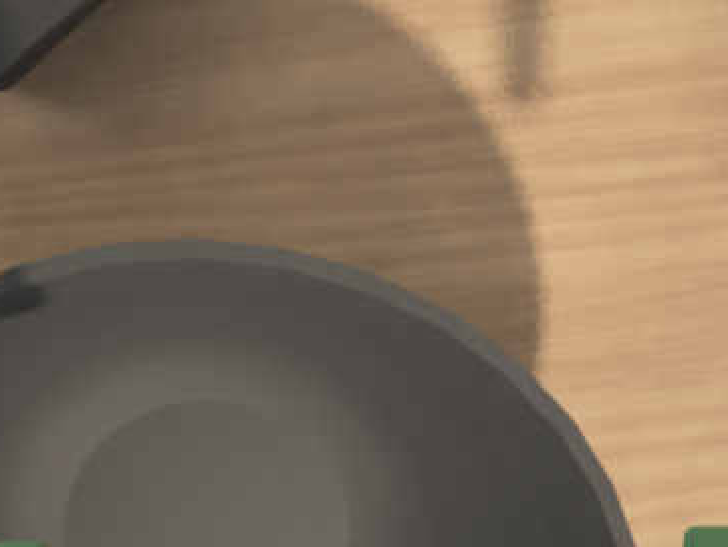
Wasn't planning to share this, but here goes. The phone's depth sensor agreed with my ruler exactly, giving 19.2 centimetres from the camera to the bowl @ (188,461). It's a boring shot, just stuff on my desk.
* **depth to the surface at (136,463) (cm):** 19.1
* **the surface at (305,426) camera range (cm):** 19.3
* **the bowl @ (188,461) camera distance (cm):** 19.2
